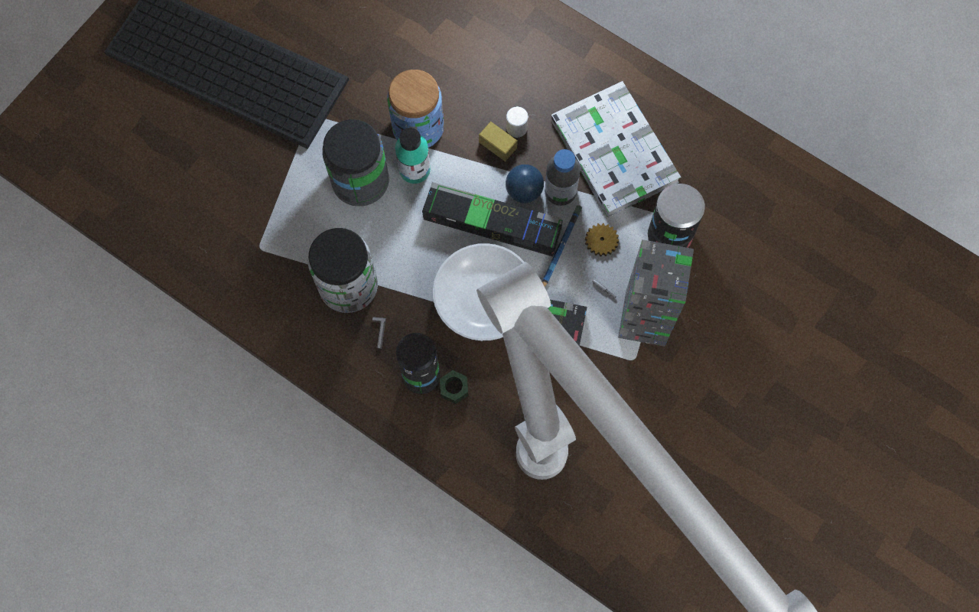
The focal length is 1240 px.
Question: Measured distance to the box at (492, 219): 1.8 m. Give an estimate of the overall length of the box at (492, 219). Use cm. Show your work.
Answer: Depth = 180.0 cm (given)
Endpoints: (426, 200), (557, 237)
Size in pixels = sqrt((557 - 426)**2 + (237 - 200)**2) = 136 px
Physical size = depth * size in pixels / focal length = 180.0 * 136 / 1240 = 19.7 cm
